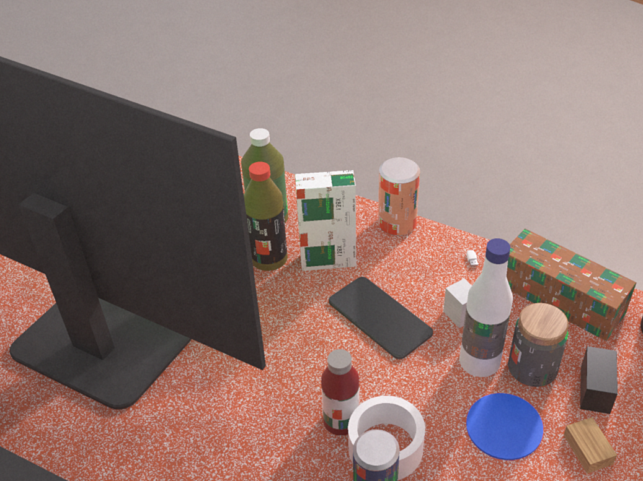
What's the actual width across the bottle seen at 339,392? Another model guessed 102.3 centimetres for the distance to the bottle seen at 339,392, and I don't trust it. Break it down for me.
Distance ≈ 102.1 cm
Opposite edges: (322, 392), (358, 392)
Apparent size = 358 − 322 = 36 px
Focal length ≈ 810 px
Actual size = distance × apparent size / focal length = 102.1 × 36 / 810 = 4.5 cm
